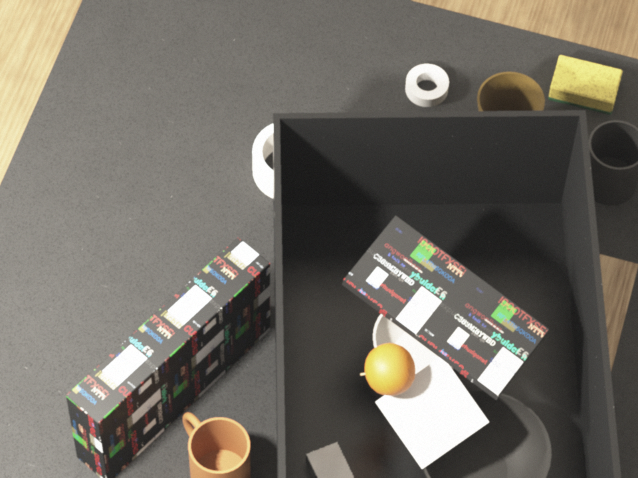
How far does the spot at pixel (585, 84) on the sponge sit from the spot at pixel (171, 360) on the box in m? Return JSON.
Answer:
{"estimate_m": 0.76}
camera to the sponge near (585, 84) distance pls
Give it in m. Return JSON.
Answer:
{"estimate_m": 3.17}
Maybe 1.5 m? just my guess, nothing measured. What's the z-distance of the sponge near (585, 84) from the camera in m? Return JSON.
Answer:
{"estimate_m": 3.17}
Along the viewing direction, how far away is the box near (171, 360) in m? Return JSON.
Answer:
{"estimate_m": 2.79}
